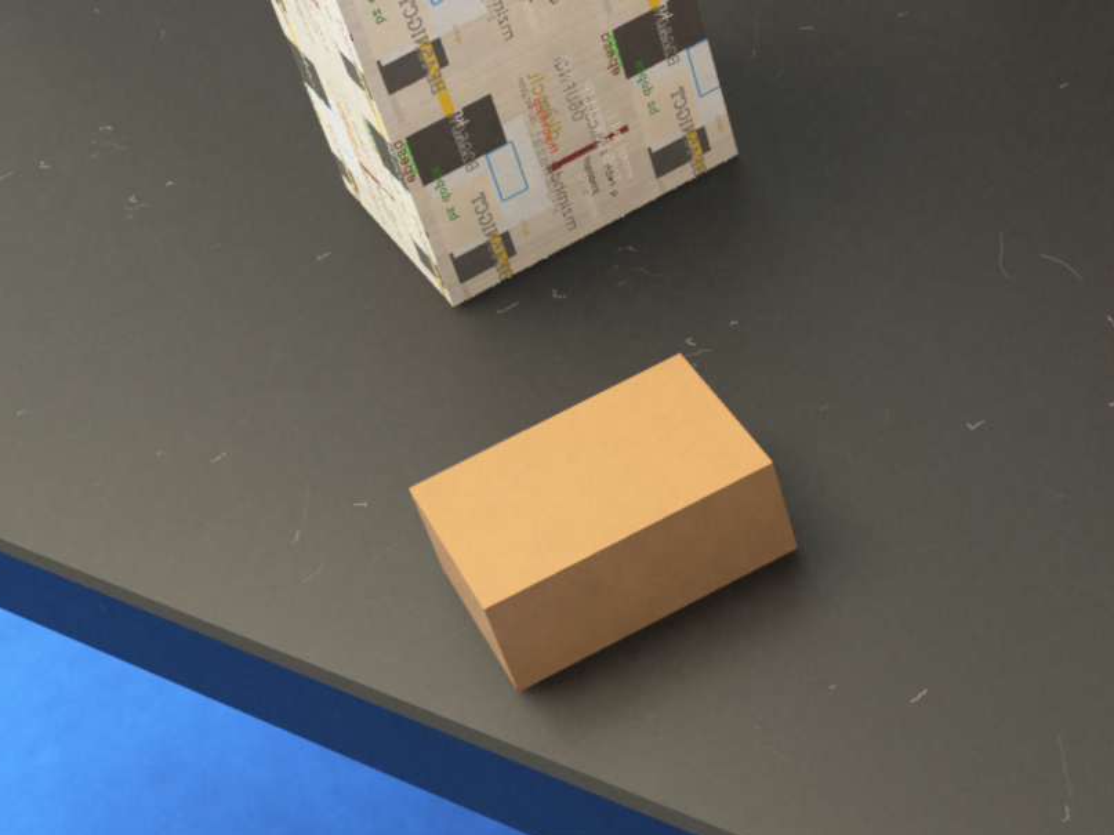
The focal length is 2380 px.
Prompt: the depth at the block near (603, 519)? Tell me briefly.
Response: Along the camera's viewing axis, the block near (603, 519) is 45.6 centimeters out.

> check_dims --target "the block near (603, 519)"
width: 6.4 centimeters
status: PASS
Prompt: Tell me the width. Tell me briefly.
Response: Width-wise, the block near (603, 519) comes in at 6.4 centimeters.

